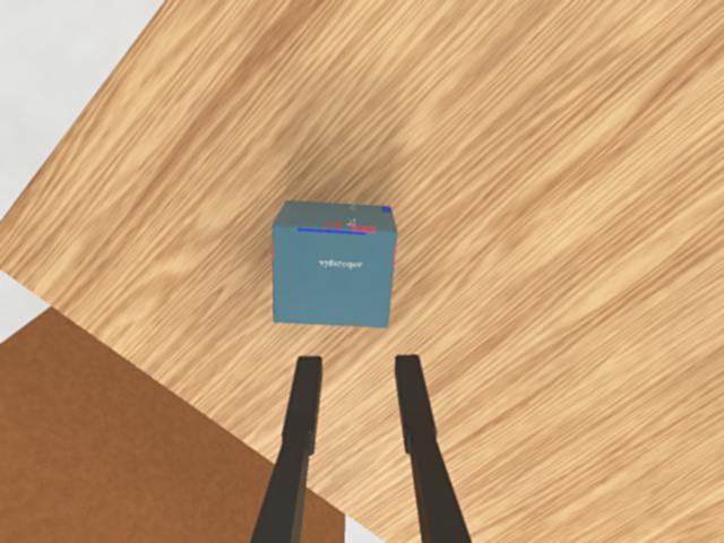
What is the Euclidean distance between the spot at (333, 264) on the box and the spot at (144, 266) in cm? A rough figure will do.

Looks like 13 cm.

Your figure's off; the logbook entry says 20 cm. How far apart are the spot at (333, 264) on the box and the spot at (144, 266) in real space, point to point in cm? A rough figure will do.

That's given as 20 cm.

